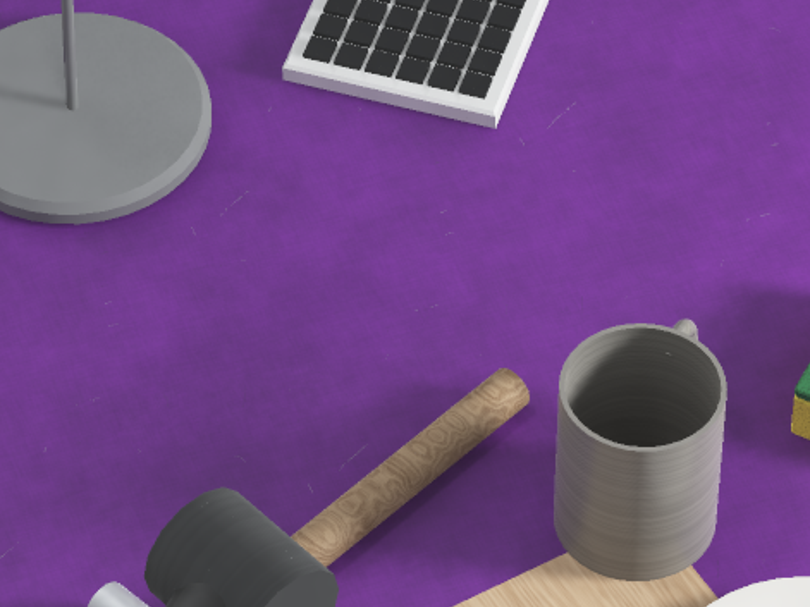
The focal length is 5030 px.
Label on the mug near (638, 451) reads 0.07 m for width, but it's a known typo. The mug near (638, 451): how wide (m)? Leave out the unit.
0.09
